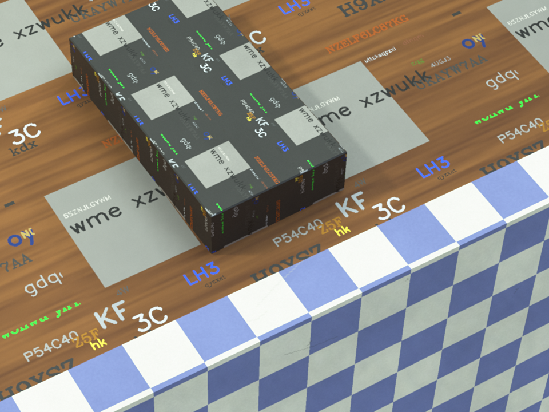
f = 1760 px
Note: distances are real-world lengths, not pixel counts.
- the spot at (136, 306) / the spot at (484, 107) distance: 26.6 cm
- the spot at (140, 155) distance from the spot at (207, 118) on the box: 5 cm
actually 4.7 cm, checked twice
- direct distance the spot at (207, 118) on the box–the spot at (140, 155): 4.7 cm
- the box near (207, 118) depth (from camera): 99.8 cm
